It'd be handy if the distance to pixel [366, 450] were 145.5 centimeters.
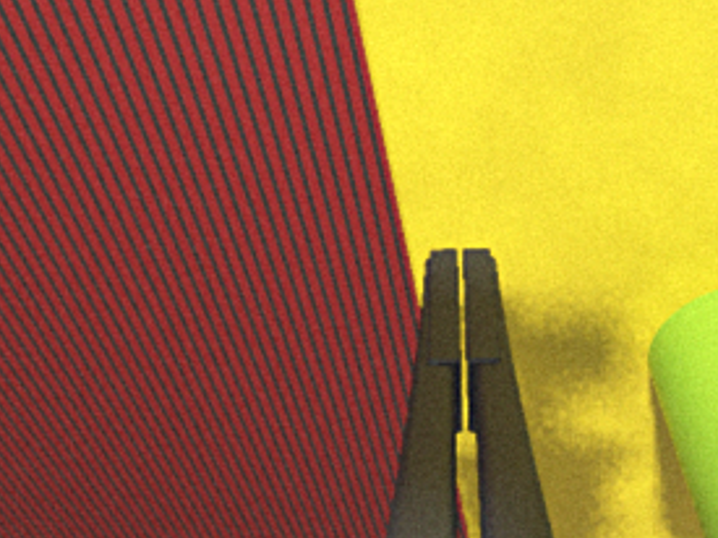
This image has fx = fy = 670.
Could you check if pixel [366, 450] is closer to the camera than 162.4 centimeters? nope
